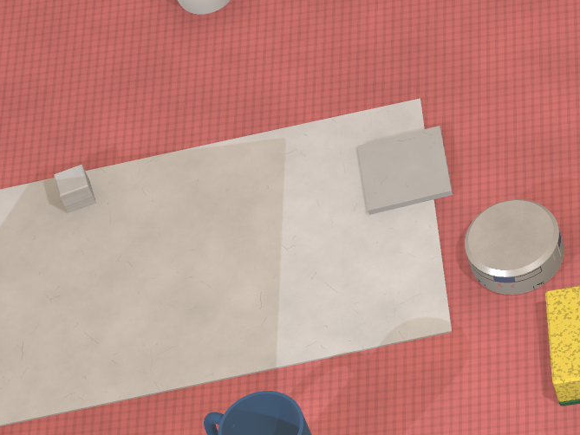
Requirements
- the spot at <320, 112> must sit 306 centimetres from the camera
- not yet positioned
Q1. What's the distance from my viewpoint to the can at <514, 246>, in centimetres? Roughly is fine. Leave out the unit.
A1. 300

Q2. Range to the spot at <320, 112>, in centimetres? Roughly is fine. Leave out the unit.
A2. 320

